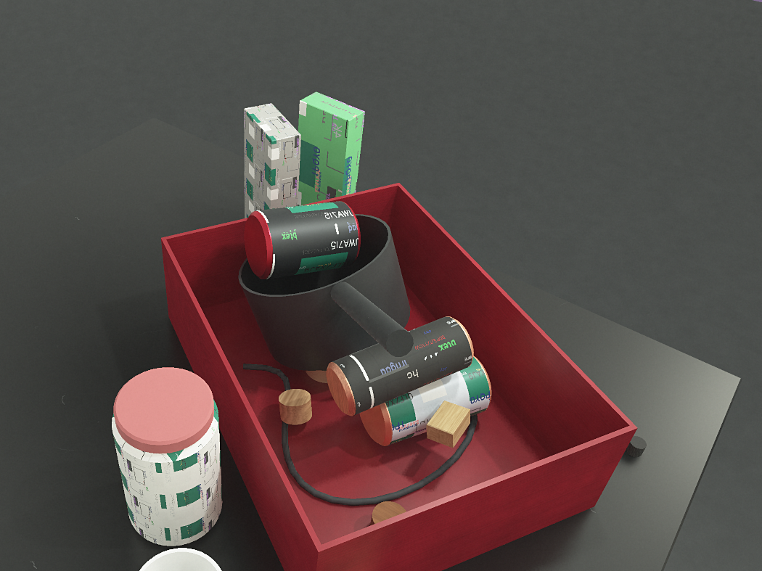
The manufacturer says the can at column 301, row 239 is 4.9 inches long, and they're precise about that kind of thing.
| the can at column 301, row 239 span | 4.9 inches |
